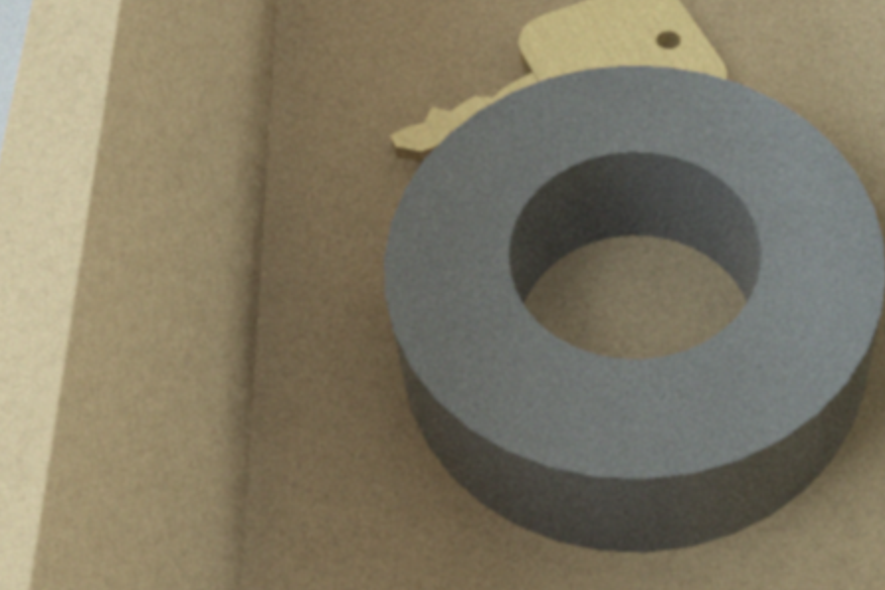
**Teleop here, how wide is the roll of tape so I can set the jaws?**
6 cm

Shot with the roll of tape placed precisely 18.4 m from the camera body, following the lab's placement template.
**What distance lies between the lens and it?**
18.4 m can't be right. It looks like about 18.4 cm.

